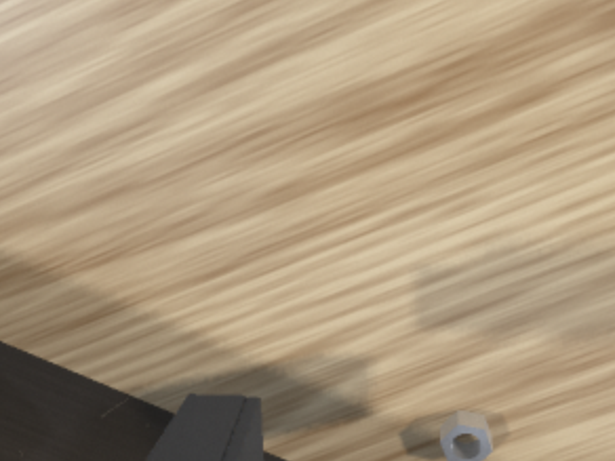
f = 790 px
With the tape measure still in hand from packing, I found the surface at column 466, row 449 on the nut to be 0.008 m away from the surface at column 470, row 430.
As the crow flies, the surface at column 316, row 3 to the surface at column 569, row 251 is 0.071 m.
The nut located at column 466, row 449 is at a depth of 0.177 m.
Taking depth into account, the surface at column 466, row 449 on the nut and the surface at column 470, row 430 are 0.008 m apart.
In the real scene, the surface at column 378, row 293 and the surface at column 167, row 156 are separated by 0.051 m, point to point.
